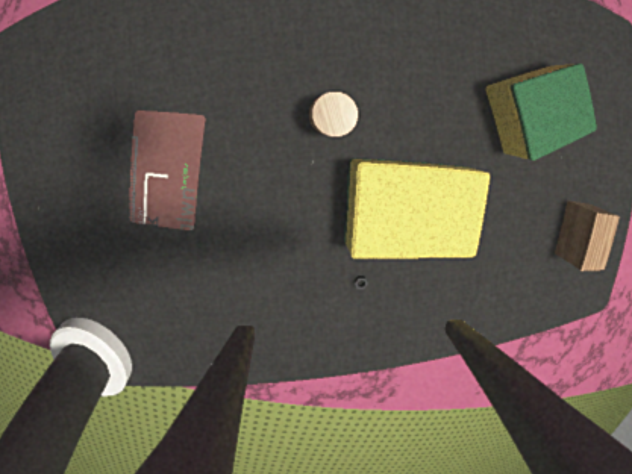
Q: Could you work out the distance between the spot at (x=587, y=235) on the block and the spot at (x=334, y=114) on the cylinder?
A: 10 in.
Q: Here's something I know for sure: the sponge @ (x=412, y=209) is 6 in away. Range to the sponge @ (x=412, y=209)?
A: 6 in.
